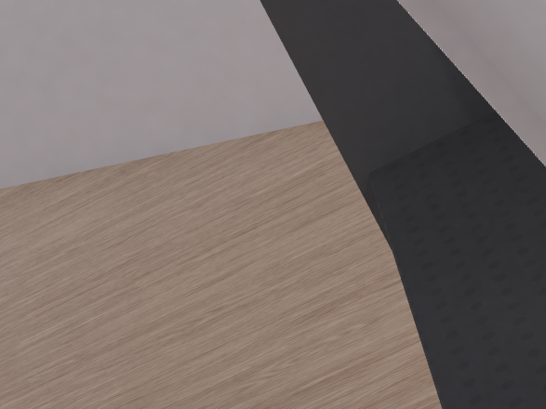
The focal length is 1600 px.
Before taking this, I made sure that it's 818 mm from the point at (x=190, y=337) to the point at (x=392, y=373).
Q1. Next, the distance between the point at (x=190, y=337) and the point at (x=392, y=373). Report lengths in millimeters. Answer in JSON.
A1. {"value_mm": 818}

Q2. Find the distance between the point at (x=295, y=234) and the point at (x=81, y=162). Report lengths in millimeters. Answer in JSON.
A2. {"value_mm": 1619}

